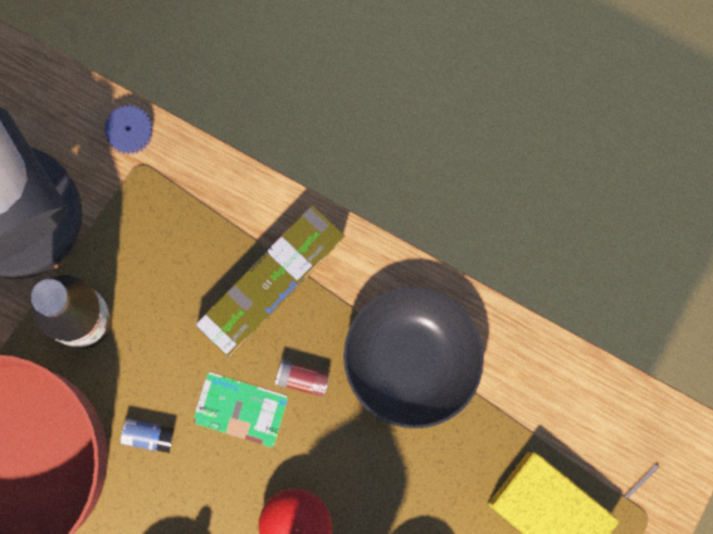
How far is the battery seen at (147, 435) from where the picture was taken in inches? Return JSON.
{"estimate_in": 46.4}
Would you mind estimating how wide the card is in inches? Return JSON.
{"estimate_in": 2.1}
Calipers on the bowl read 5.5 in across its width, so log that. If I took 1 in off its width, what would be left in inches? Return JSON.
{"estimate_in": 4.5}
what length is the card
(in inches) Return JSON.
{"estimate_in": 3.3}
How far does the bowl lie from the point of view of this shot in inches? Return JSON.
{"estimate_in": 47.8}
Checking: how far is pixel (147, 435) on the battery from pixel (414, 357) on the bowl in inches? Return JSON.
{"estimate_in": 11.1}
